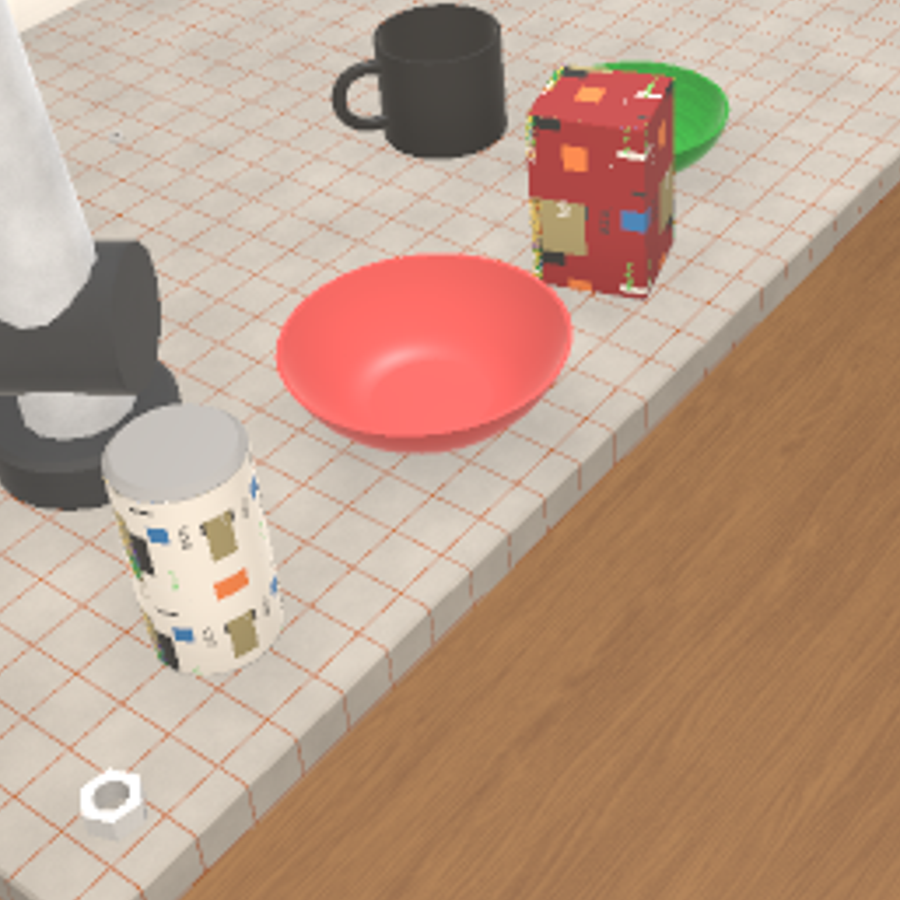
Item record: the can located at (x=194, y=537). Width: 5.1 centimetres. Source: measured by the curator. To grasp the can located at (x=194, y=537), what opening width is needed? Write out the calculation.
Physical span = 5.1 cm (as stated)
So the width is 5.1 cm.
